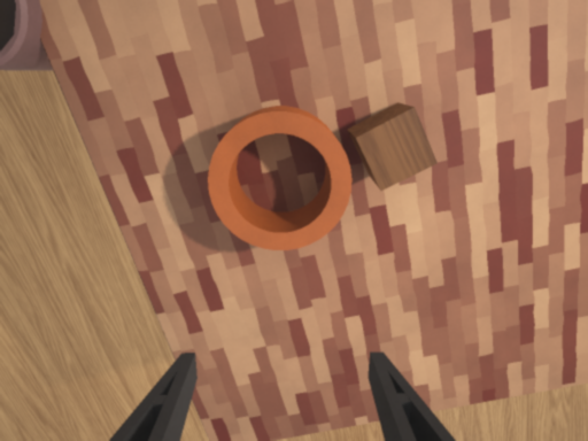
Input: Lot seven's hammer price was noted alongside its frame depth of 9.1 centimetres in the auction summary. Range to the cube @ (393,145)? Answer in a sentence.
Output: The camera is 28.3 centimetres from the cube @ (393,145).
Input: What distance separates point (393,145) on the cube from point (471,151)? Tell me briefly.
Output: Looks like 9.2 centimetres.
